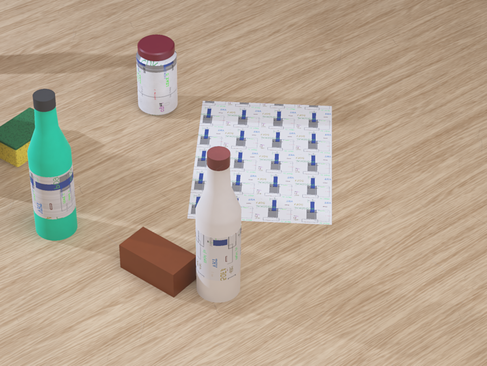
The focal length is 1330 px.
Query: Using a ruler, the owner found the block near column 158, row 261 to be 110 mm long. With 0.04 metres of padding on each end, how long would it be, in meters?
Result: 0.19 metres
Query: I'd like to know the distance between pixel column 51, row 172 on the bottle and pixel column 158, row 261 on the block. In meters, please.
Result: 0.19 metres
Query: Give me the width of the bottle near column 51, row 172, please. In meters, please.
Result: 0.06 metres
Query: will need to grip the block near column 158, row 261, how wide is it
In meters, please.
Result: 0.06 metres
